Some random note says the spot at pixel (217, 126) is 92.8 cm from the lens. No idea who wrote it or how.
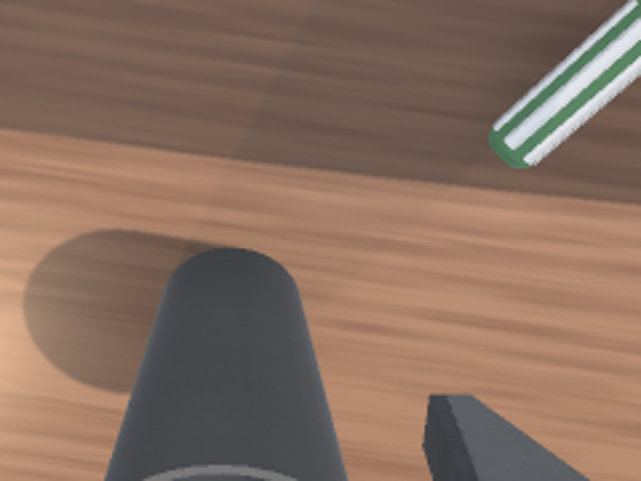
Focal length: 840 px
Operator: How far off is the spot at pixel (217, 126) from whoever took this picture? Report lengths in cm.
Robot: about 28.2 cm
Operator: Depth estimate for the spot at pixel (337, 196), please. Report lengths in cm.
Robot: about 30 cm
